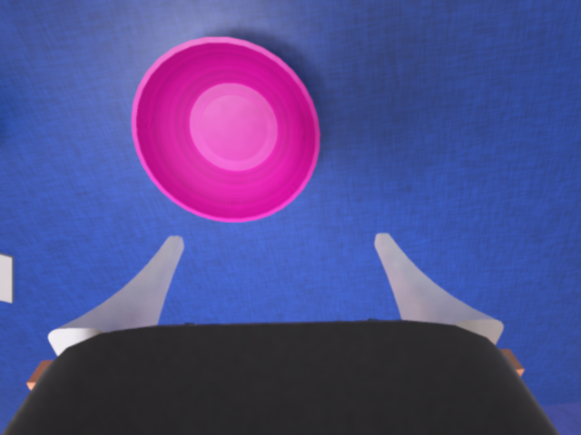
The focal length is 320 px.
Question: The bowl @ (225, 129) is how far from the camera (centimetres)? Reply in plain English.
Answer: The depth of the bowl @ (225, 129) is 26.5 cm.

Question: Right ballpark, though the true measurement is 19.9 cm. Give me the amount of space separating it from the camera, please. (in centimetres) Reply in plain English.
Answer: The bowl @ (225, 129) sits 19.9 cm from the camera.

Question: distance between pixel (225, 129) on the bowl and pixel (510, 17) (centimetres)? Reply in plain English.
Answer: Pixel (225, 129) on the bowl and pixel (510, 17) are 17 cm apart.

